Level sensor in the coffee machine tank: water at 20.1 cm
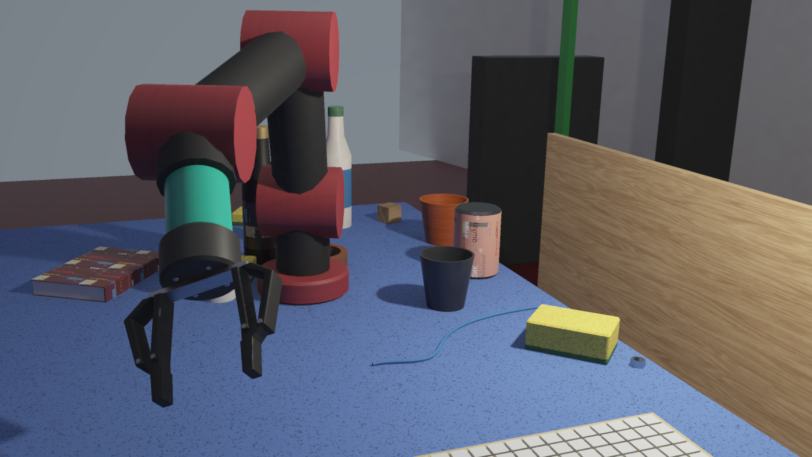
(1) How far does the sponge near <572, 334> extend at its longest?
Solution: 11 cm
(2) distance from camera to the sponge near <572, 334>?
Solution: 97.6 cm
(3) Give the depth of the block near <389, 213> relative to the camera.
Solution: 157.4 cm
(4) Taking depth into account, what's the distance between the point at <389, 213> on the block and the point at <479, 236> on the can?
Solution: 36.3 cm
